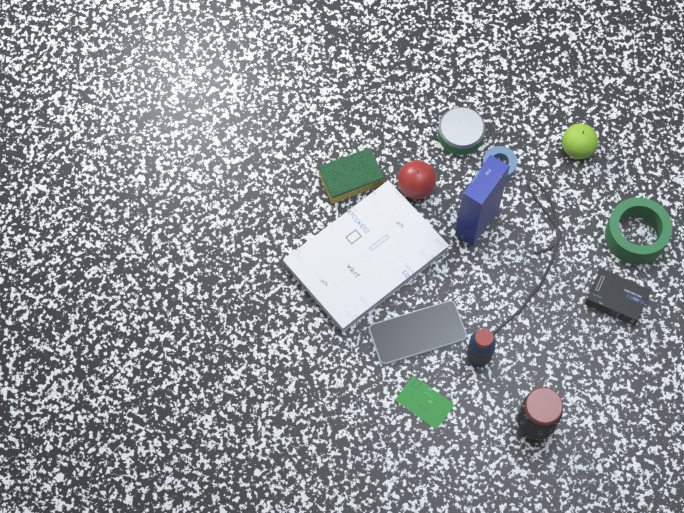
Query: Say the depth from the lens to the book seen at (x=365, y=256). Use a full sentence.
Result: The camera is separated from the book seen at (x=365, y=256) by 7 ft.
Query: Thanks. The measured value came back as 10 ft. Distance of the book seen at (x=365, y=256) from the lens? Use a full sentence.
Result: The distance between the lens and the book seen at (x=365, y=256) is 10 ft.
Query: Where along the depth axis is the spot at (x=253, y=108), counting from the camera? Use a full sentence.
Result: The camera depth at the spot at (x=253, y=108) is 11 ft.
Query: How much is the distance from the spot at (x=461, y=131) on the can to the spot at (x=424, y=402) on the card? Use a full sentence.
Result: In the real scene, the spot at (x=461, y=131) on the can and the spot at (x=424, y=402) on the card are separated by 2 ft, point to point.
